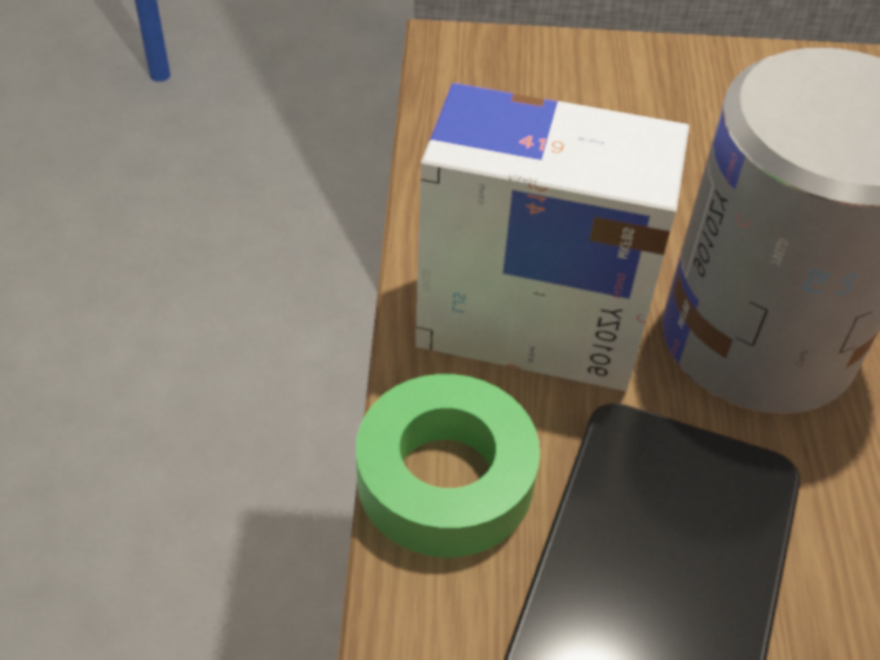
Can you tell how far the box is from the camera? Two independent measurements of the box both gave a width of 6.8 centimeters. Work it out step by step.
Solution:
True span = 6.8 cm (as stated)
Edge pixels: (420, 214), (662, 259)
Span in pixels = √((662 − 420)² + (259 − 214)²) = 246 px
Focal length ≈ 1100 px
Distance from the camera = focal length × true span / span in pixels = 1100 × 6.8 / 246 = 30.4 cm
